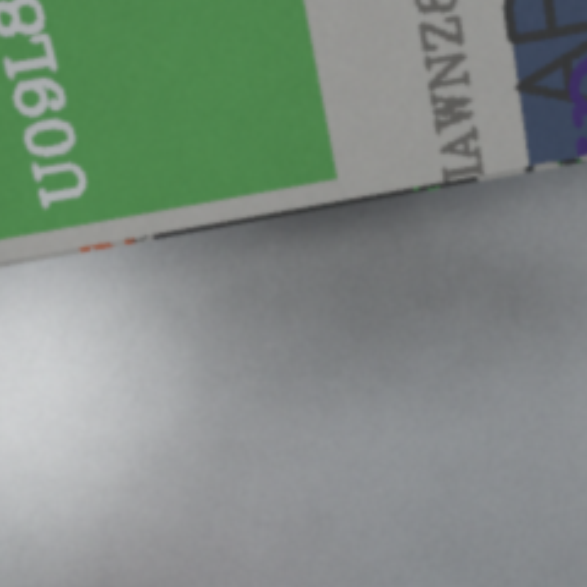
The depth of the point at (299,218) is 15 cm.
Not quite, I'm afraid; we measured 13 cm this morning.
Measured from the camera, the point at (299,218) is 13 cm away.
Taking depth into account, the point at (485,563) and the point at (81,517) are 6 cm apart.
